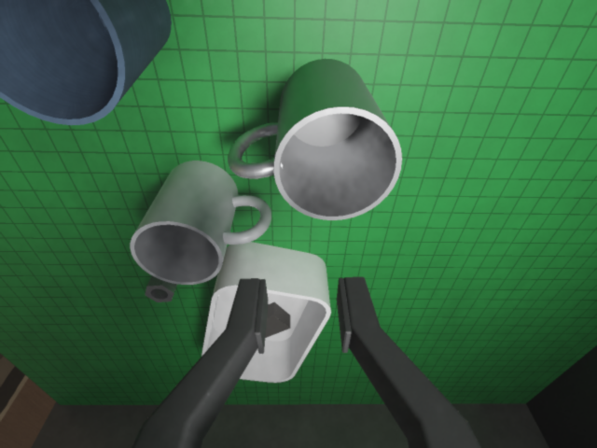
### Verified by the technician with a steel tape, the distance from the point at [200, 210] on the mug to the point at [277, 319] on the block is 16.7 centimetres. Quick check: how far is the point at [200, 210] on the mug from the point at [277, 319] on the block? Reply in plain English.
I get 16.7 centimetres.

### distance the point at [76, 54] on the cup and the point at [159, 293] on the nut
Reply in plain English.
I get 21.3 centimetres.

